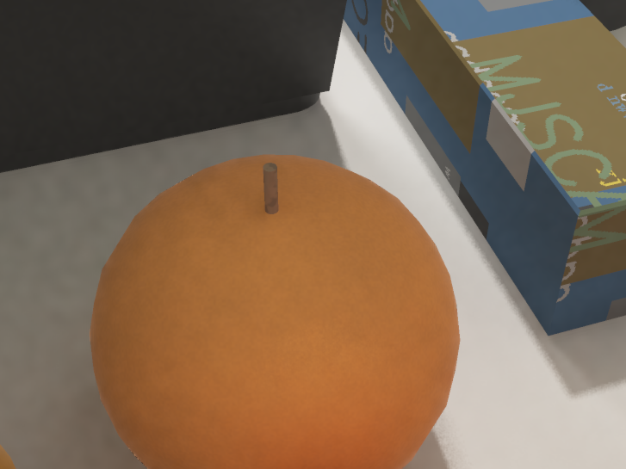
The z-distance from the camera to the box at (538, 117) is 10 inches.
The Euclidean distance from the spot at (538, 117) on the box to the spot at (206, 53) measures 3.7 inches.
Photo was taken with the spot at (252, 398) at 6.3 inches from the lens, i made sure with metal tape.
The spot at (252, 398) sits 6.3 inches from the camera.
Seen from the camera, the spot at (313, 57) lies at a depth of 10.9 inches.
